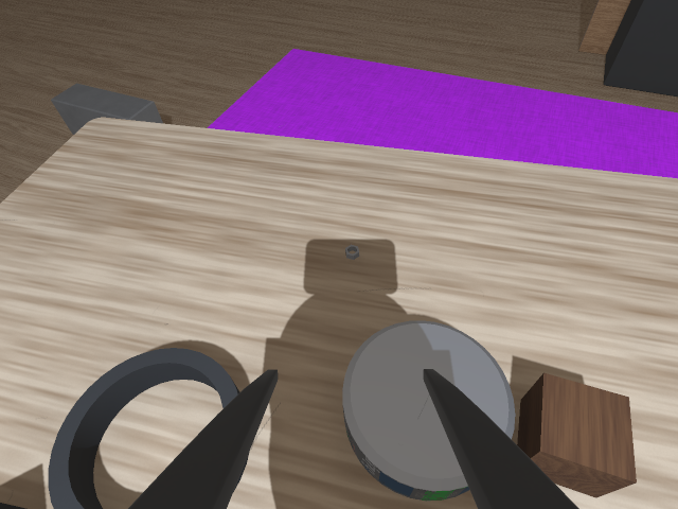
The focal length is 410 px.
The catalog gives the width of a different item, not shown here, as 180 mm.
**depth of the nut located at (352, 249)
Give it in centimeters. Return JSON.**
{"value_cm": 30.5}

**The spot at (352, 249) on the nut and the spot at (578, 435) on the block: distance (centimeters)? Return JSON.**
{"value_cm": 17.8}

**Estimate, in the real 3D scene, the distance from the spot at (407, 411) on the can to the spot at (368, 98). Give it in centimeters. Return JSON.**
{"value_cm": 34.8}

